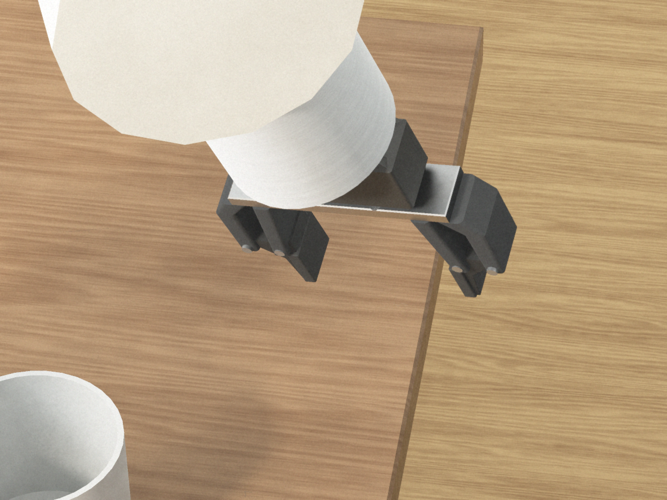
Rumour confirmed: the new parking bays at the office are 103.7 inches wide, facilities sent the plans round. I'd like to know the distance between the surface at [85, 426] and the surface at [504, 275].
56.6 inches

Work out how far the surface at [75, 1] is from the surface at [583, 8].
87.1 inches

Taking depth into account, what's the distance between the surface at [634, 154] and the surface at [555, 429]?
15.4 inches

